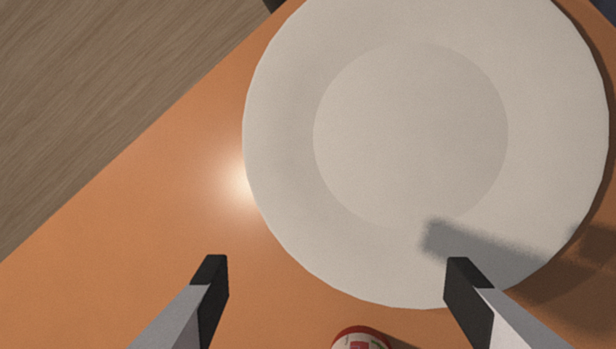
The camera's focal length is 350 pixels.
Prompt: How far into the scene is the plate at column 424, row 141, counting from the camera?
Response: 28.2 centimetres

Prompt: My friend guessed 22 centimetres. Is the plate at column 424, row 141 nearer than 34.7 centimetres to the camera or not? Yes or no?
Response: Yes

